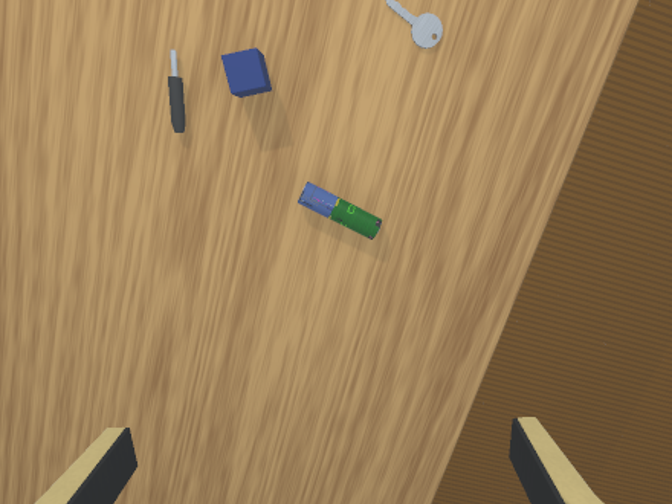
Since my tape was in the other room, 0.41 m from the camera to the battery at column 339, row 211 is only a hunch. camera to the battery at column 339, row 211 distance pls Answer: 0.332 m
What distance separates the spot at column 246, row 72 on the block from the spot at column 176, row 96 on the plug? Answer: 0.06 m
